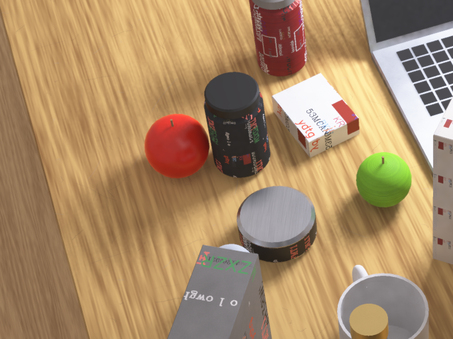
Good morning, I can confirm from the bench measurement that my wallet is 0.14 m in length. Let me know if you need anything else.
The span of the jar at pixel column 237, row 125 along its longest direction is 0.12 m.
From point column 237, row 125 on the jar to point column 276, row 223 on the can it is 0.12 m.
